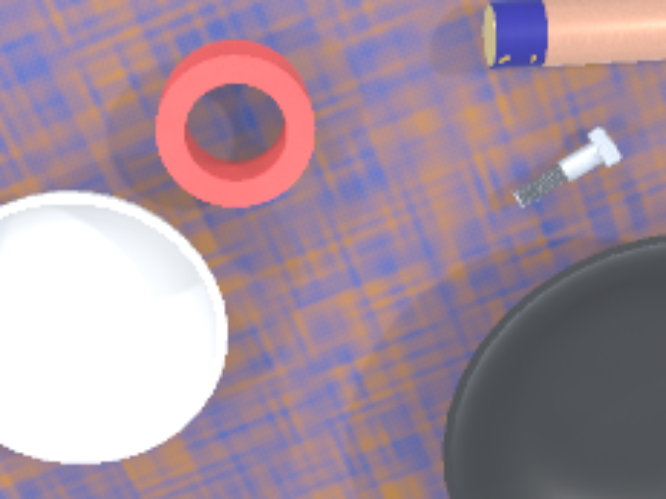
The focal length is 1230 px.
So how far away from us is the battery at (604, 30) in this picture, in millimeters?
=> approximately 374mm
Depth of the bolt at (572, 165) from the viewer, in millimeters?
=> approximately 403mm
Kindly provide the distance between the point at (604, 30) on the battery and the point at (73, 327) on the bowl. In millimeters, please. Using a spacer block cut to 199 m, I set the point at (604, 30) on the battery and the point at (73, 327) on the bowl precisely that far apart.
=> It looks closer to 199mm, so I'd double-check that 199 m.
